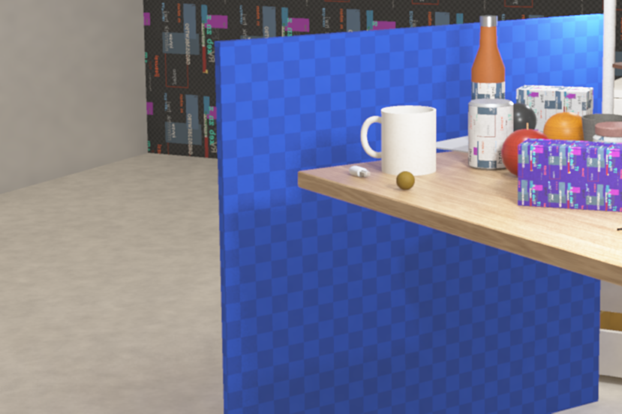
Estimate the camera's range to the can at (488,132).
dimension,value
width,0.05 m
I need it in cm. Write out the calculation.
True size = 5.0 cm (from the question)
Endpoints: (468, 134), (509, 134)
Apparent size = 509 − 468 = 41 px
Focal length ≈ 1490 px
Depth = focal length × true size ÷ apparent size = 1490 × 5.0 ÷ 41 = 181.7 cm
